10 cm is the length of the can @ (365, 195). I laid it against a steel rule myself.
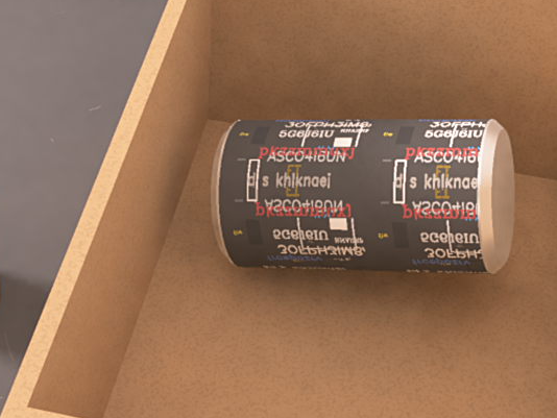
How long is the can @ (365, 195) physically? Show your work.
Actual span = 10.0 cm (as stated)
So the length is 10.0 cm.
